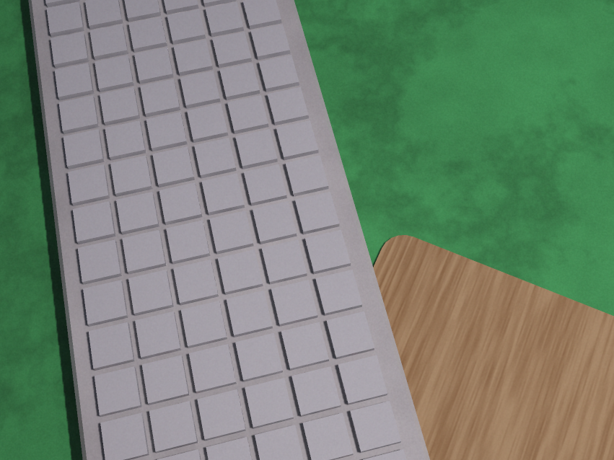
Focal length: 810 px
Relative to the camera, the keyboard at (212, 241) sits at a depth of 0.35 m.
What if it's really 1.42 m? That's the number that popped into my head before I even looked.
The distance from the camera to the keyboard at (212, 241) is 0.35 m.
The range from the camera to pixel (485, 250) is 0.36 m.
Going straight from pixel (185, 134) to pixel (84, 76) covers 0.06 m.
